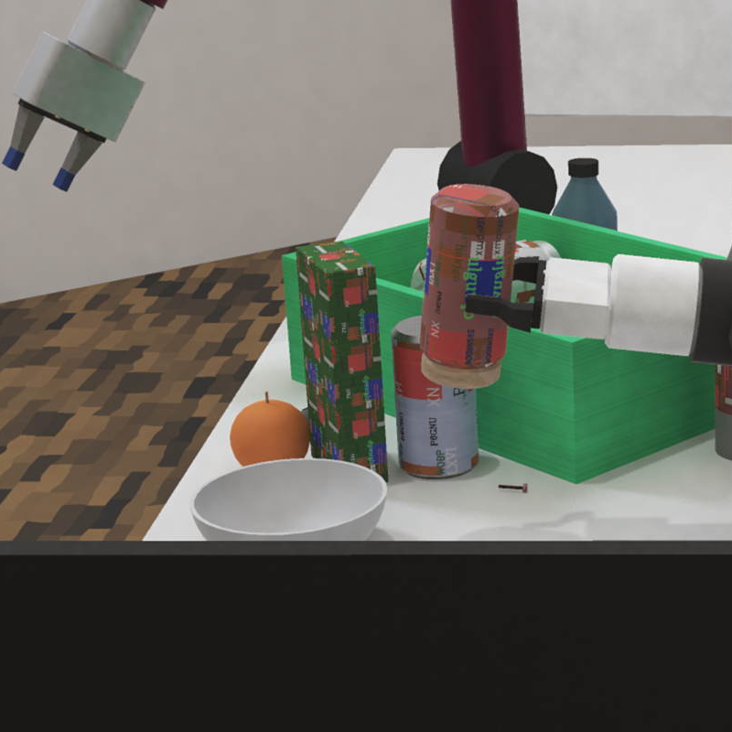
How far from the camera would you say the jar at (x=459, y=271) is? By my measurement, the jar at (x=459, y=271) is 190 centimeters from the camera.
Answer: Along the camera's viewing axis, the jar at (x=459, y=271) is 190 centimeters out.
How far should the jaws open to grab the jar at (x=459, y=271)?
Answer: Measured across, the jar at (x=459, y=271) comes to 9 centimeters.
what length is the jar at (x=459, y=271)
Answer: The true length of the jar at (x=459, y=271), not its pixel size, is 20 centimeters.
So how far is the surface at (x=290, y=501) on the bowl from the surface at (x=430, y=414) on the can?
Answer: Going straight from the surface at (x=290, y=501) on the bowl to the surface at (x=430, y=414) on the can covers 19 centimeters.
